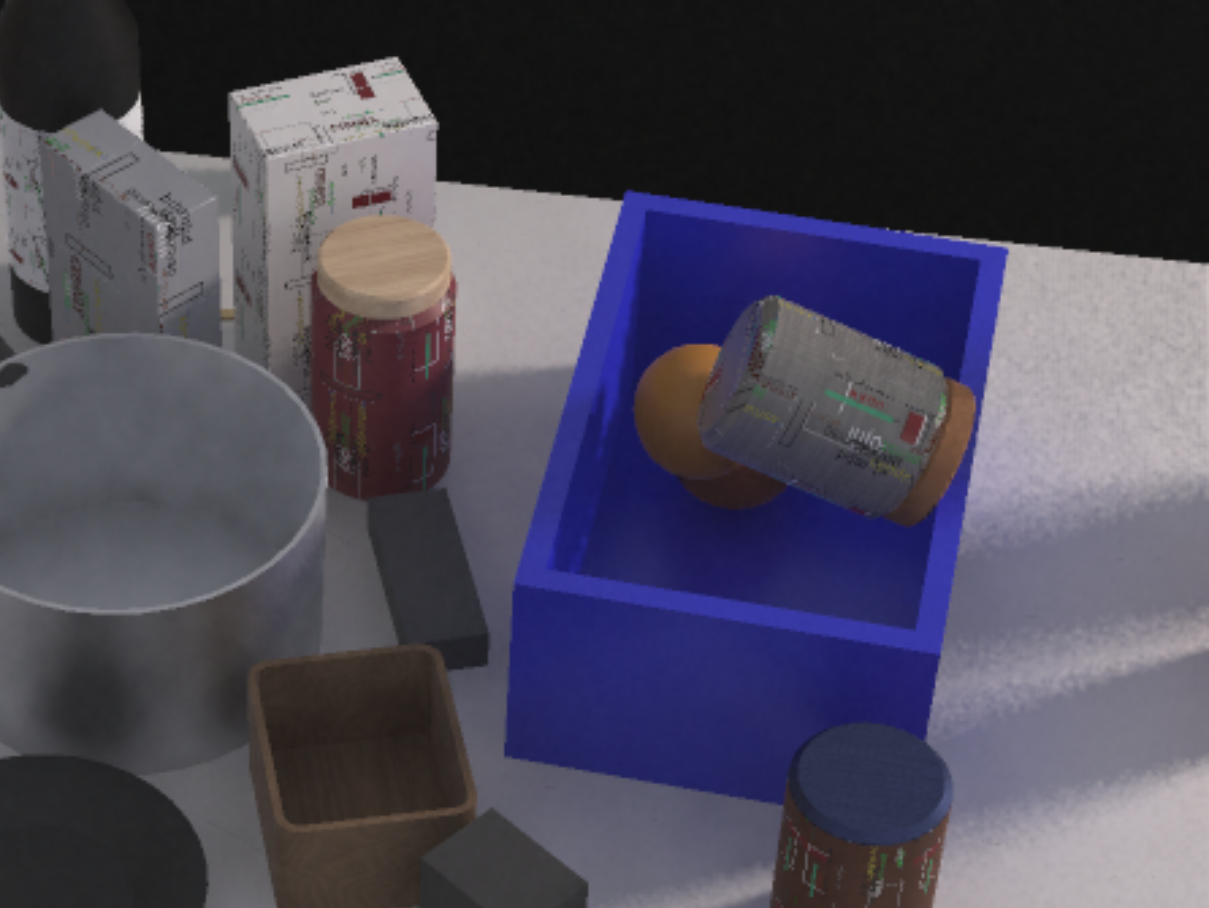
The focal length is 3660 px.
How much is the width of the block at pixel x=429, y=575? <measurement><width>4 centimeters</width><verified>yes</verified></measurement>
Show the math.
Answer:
Actual size = 4.0 cm (from the question)
There's nothing to calculate: the width is 4.0 cm.
